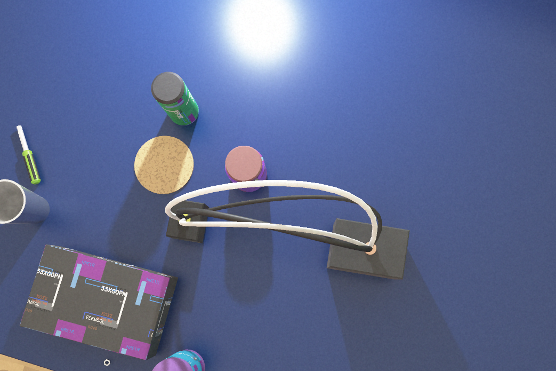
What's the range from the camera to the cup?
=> ~38 inches.
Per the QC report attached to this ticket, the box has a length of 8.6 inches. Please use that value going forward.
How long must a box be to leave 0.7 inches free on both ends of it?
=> 10 inches.
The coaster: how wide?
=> ~4.1 inches.
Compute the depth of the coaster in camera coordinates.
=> ~39.5 inches.
